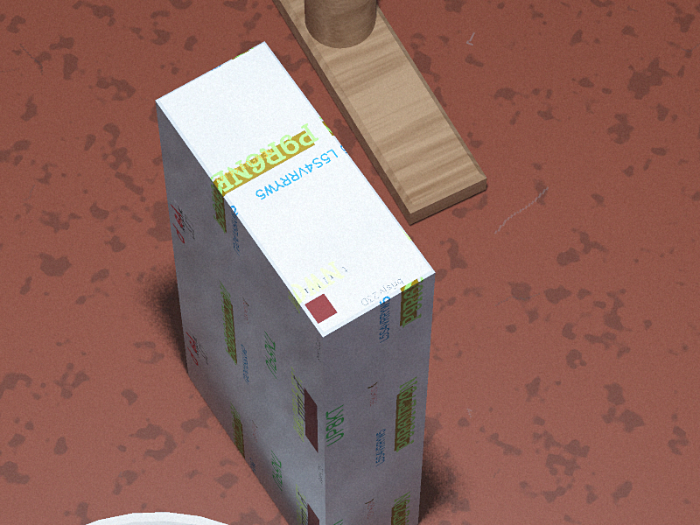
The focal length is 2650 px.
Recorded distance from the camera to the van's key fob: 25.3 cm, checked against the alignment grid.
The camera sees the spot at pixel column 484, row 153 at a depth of 93 cm.
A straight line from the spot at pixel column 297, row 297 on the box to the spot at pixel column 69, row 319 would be 21.4 cm long.
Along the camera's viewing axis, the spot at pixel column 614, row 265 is 91 cm out.
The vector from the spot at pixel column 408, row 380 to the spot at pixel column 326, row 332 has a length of 6.6 cm.
